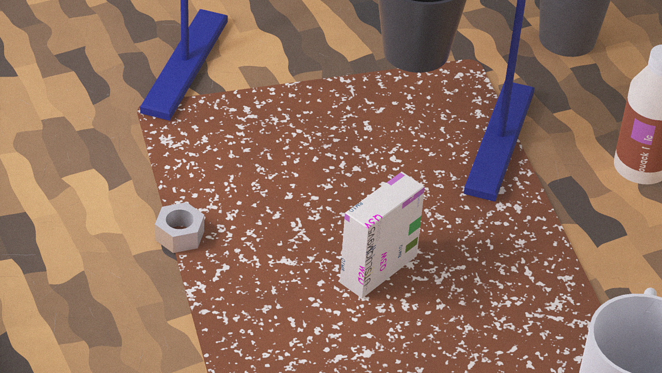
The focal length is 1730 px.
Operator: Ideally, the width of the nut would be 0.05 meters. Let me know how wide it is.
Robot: 0.04 meters
